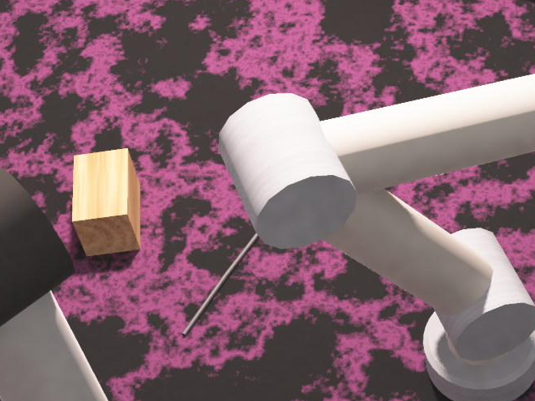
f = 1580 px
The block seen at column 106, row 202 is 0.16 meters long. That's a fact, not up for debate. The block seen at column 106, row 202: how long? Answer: 0.16 meters
